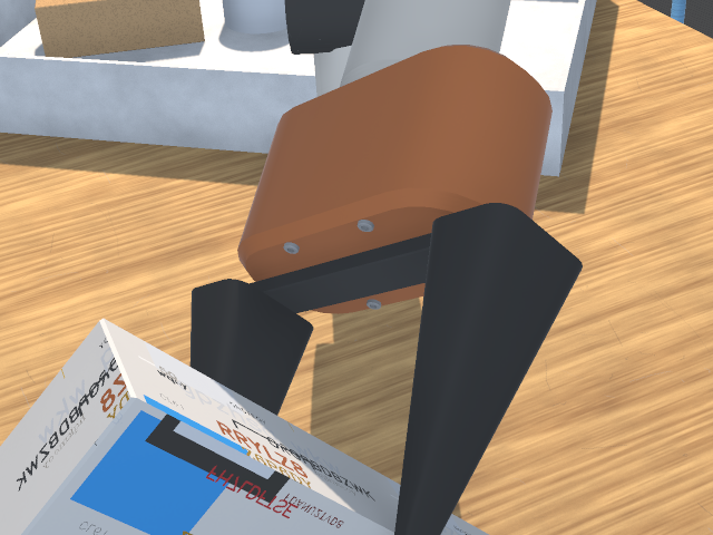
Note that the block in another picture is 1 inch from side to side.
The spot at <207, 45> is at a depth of 45.5 inches.
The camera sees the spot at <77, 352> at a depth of 10.8 inches.
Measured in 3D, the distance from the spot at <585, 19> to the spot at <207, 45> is 14.9 inches.
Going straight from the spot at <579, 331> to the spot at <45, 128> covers 20.8 inches.
